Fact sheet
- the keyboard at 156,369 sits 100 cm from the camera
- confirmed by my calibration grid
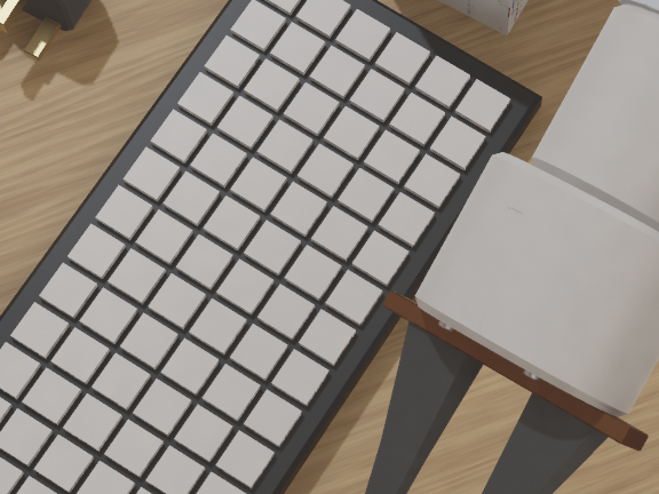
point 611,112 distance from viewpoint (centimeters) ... 79
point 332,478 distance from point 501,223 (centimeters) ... 24
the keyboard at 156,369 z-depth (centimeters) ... 100
